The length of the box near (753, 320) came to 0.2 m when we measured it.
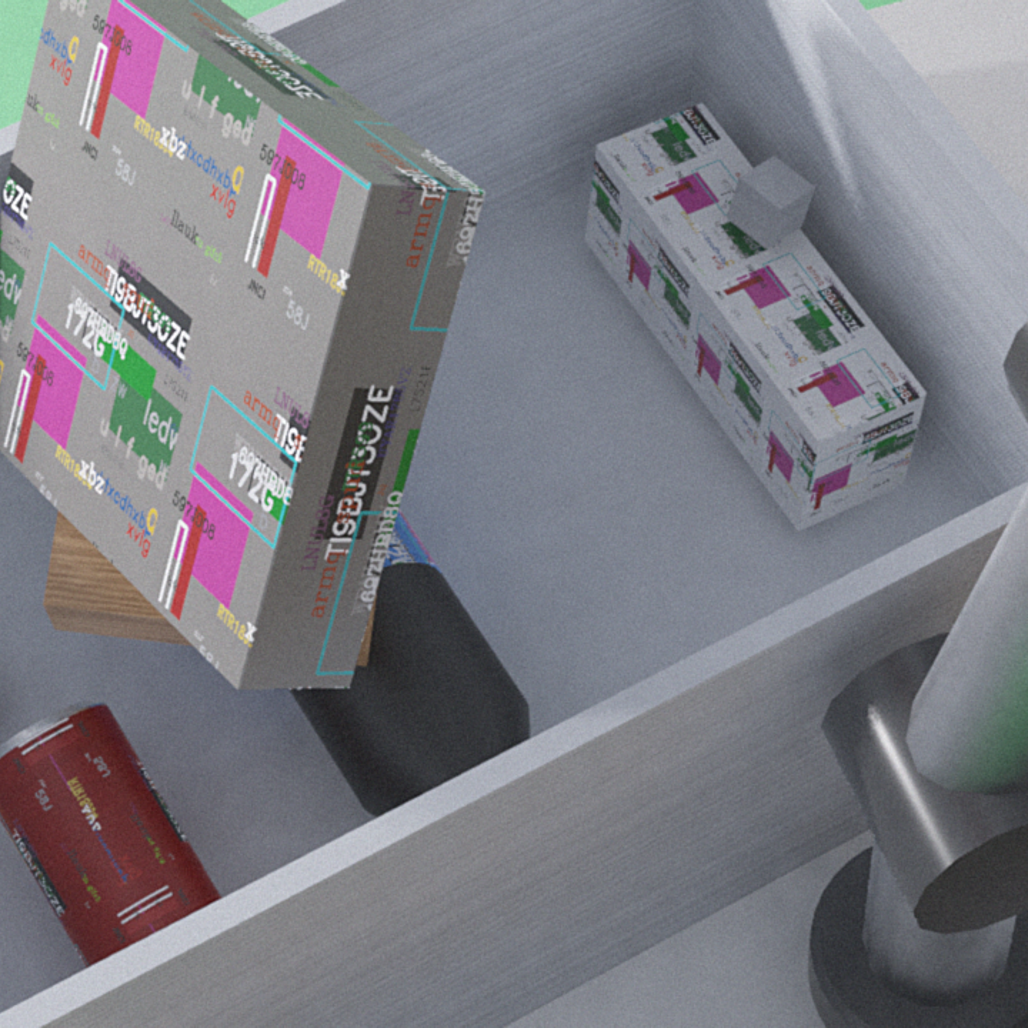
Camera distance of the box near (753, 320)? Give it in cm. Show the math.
Physical size: about 20.0 cm, as given
Edges: (622, 135), (884, 492)
Size in pixels = sqrt((884 - 622)^2 + (492 - 135)^2) = 443 px
Focal length: about 3740 px
Distance = focal length * physical size / size in pixels = 3740 * 20.0 / 443 = 168.8 cm
